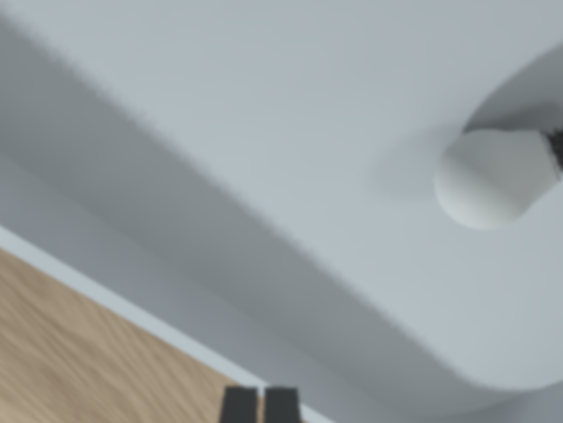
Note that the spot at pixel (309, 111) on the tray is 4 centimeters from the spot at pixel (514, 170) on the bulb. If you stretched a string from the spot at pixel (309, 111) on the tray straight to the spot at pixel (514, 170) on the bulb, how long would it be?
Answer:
A straight line from the spot at pixel (309, 111) on the tray to the spot at pixel (514, 170) on the bulb would be 4 centimeters long.
